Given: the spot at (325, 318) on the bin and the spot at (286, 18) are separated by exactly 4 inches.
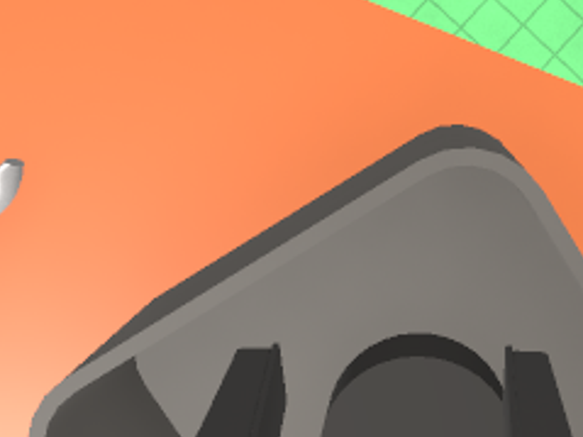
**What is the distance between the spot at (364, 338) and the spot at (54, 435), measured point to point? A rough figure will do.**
4 inches

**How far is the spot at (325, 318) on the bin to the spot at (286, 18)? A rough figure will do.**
4 inches

